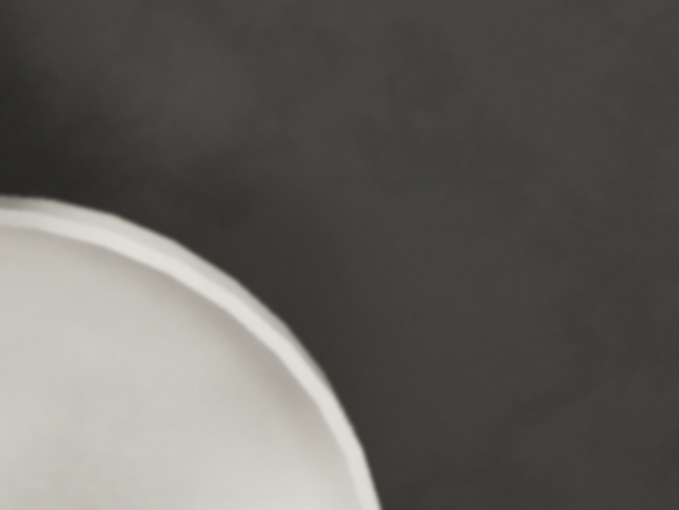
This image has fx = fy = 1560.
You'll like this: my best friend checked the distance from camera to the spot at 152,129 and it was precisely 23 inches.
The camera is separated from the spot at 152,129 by 23 inches.
